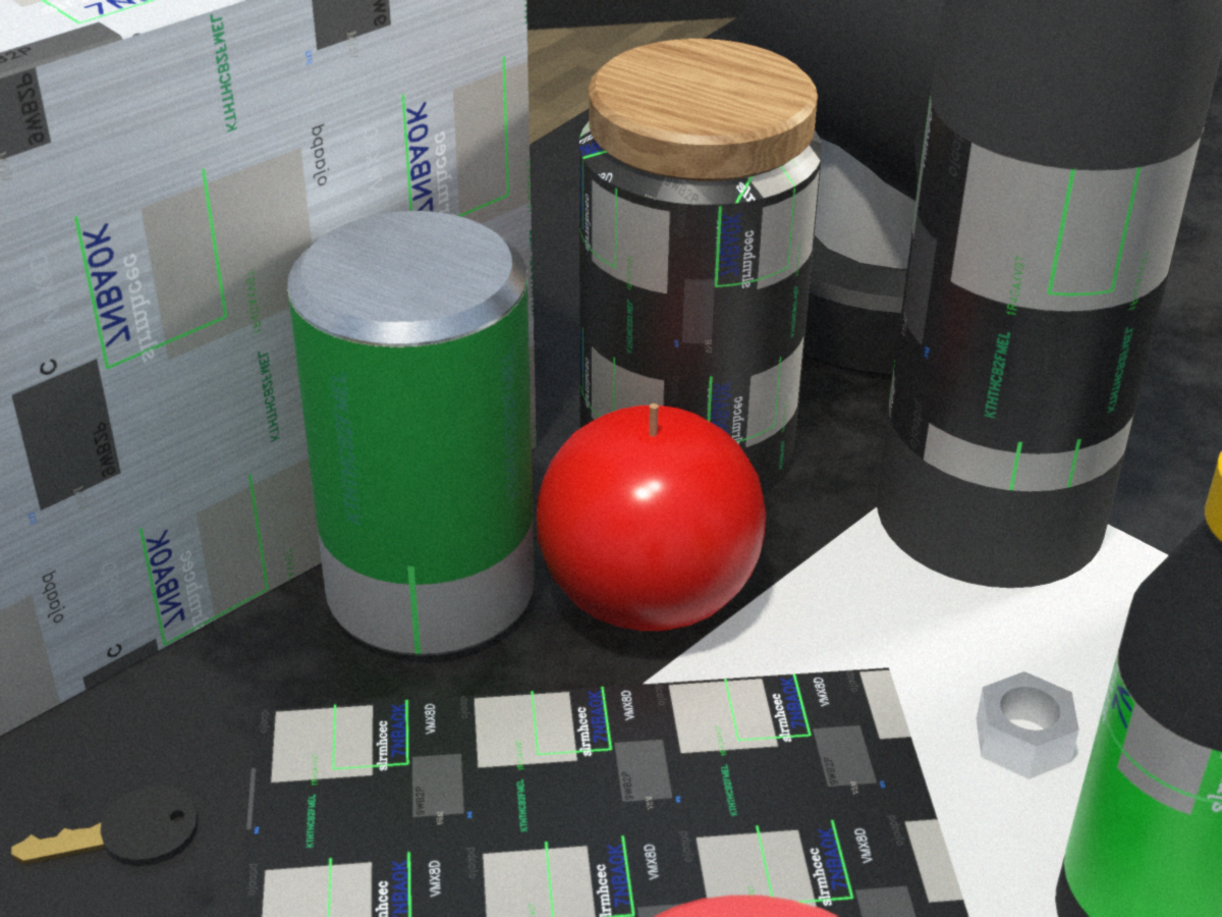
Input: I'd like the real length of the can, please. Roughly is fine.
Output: It's 13 cm long.
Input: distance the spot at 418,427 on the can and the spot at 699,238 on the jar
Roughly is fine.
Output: roughly 11 cm
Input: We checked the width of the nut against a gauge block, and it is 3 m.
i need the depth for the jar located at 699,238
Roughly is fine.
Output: 52 cm.
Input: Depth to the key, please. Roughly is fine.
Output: Looks like 47 cm.
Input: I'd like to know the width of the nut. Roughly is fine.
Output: About 3 cm, going by the photo. Is 3 m a typo?
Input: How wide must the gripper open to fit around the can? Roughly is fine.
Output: I'd estimate 6 cm.
